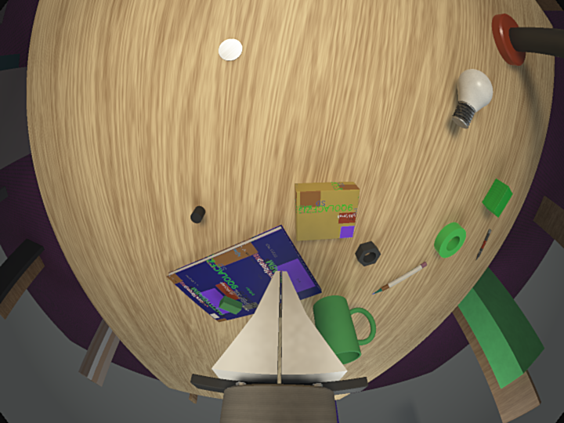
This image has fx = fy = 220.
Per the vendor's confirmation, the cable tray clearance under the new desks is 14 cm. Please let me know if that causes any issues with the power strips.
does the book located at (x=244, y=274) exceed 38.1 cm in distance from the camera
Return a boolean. False
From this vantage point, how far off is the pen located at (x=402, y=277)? Around 33.6 cm
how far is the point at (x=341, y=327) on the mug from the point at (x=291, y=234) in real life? Around 17.3 cm
